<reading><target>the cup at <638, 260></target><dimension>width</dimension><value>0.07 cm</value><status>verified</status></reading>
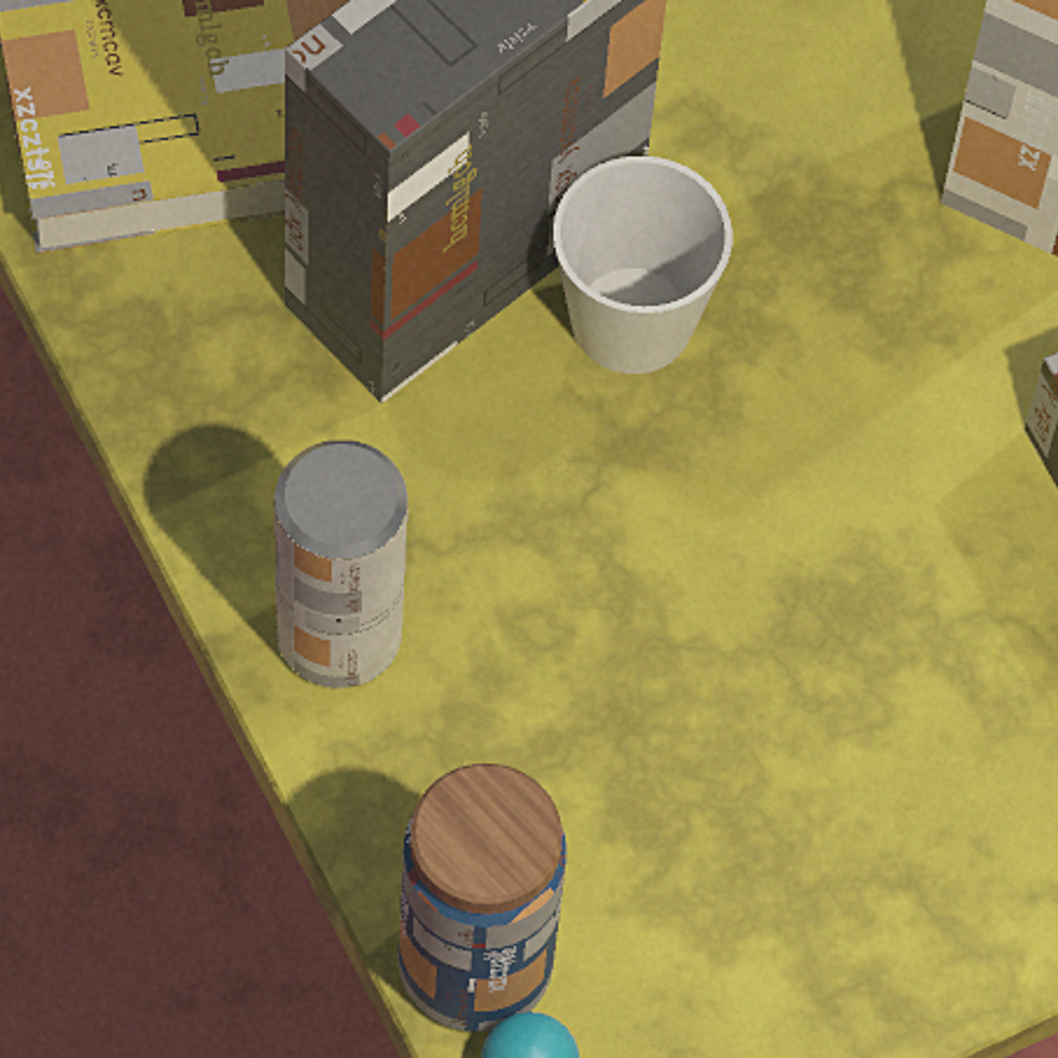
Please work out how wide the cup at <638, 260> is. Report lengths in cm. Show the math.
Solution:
0.07 cm can't be right, so I'll go by the picture.
Depth ≈ 220.3 cm
Edge pixels: (564, 279), (729, 246)
Apparent span = √((729 - 564)² + (279 - 246)²) = 168 px
Focal length ≈ 5240 px
Physical span = depth × apparent span / focal length = 220.3 × 168 / 5240 = 7.1 cm
